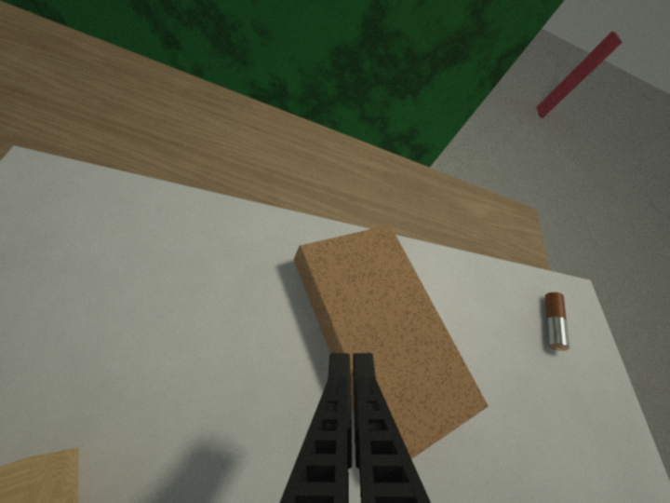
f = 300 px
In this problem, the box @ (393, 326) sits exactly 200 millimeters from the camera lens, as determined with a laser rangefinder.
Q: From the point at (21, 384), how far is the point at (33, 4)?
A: I get 791 millimeters.
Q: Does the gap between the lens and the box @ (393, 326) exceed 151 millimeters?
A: Yes
